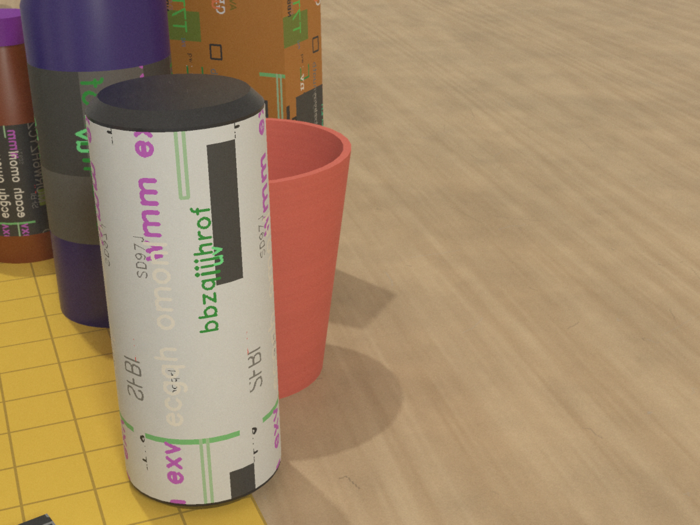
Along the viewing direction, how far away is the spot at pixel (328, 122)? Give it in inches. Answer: 30.4 in.
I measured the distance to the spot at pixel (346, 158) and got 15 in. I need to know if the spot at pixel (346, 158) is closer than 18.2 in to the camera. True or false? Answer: True.
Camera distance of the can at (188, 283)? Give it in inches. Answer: 12 in.
